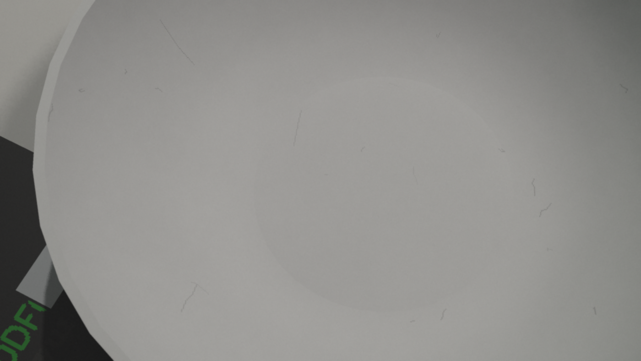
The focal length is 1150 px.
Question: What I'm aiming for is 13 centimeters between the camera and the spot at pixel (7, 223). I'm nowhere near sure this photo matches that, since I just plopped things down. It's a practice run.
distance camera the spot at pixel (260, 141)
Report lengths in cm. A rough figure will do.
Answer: I'd say 34 centimeters.

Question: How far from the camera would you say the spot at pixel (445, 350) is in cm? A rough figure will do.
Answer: Its depth is about 31 centimeters.

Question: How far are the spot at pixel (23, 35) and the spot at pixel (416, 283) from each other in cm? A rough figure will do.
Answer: About 15 centimeters, straight-line.

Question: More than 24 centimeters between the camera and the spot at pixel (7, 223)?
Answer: yes

